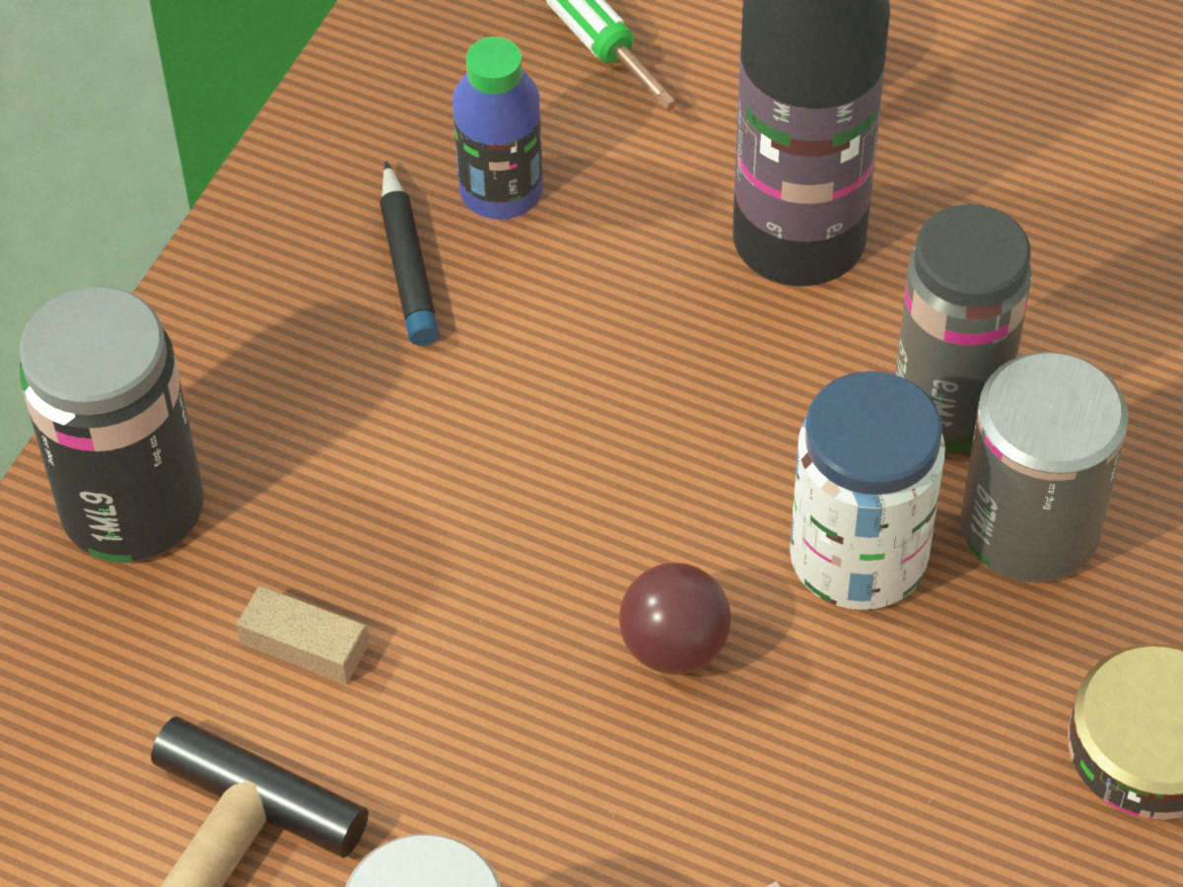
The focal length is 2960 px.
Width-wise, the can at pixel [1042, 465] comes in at 0.07 meters.
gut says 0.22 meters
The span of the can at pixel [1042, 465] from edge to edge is 0.07 meters.
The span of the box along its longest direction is 0.07 meters.
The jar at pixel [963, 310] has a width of 0.06 meters.
